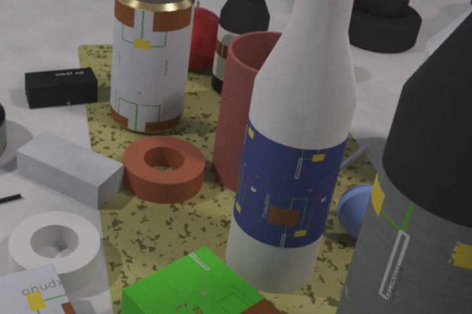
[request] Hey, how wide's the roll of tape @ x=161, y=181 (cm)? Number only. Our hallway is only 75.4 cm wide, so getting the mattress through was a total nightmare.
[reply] 6.1
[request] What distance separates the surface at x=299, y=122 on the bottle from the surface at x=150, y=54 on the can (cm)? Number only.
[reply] 19.7
